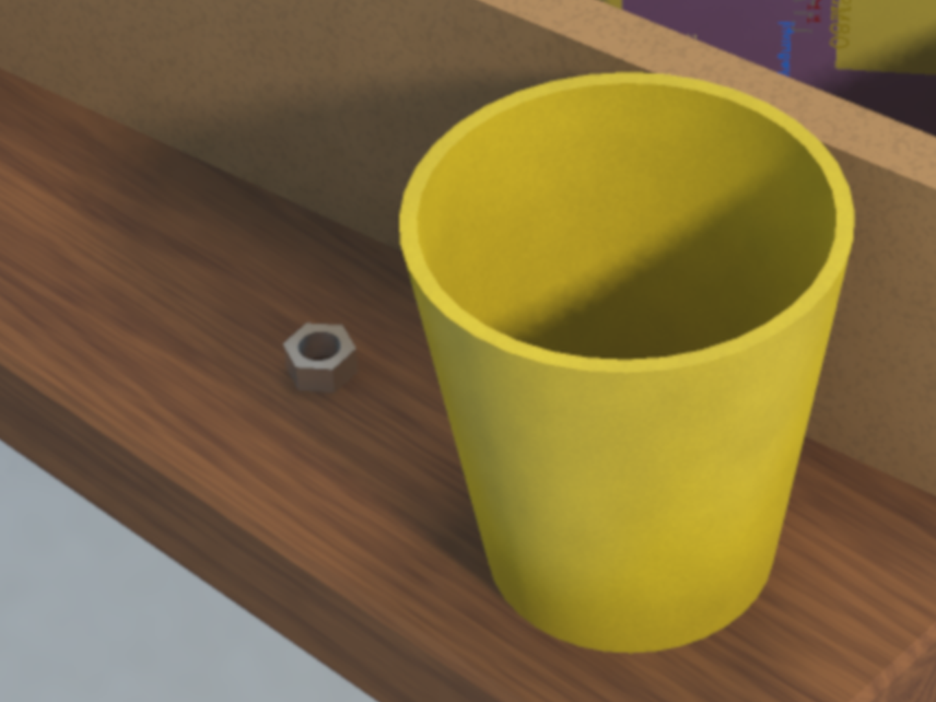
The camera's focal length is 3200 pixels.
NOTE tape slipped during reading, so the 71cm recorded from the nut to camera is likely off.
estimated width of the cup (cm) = 7.1
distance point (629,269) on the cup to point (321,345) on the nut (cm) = 7.8
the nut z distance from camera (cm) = 65
